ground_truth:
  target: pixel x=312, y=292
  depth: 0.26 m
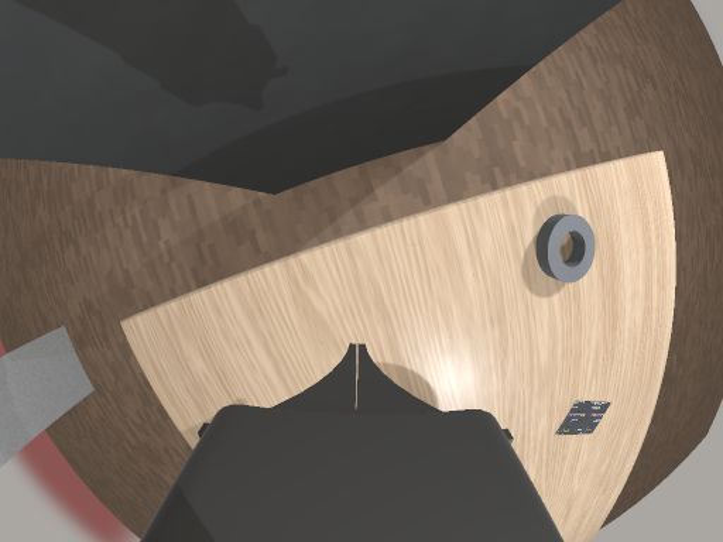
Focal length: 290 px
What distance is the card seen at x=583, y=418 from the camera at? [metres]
~0.296 m
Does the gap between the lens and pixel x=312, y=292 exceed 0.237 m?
yep
